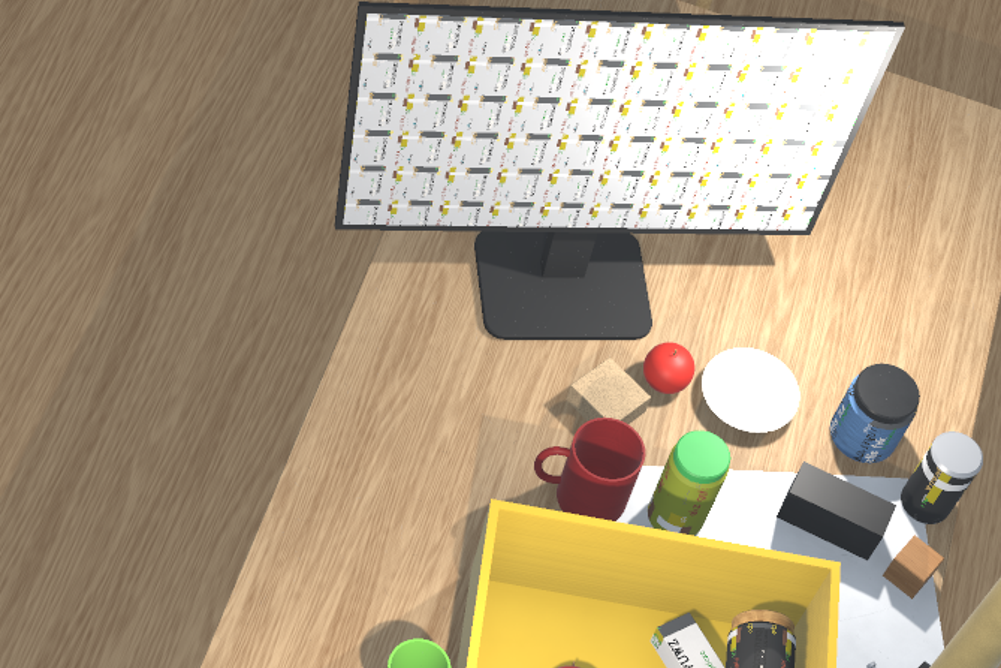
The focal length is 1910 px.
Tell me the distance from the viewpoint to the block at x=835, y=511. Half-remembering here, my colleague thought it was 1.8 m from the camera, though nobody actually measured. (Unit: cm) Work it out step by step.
Physical span ≈ 12.6 cm
Endpoints: (789, 488), (883, 533)
Apparent span = sqrt((883 - 789)^2 + (533 - 488)^2) = 104 px
Distance from the camera = focal length * physical span / apparent span = 1910 * 12.6 / 104 = 231.4 cm
